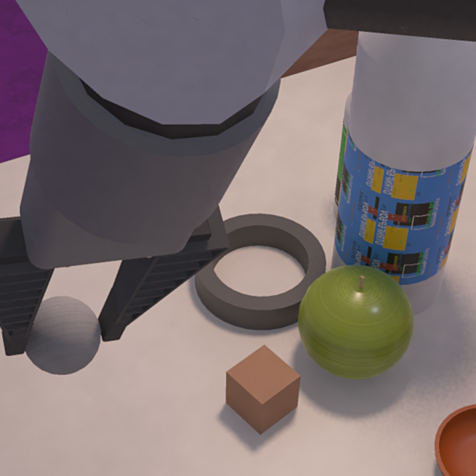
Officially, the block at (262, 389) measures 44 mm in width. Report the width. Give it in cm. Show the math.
Real size = 4.4 cm (given)
So the width is 4.4 cm.
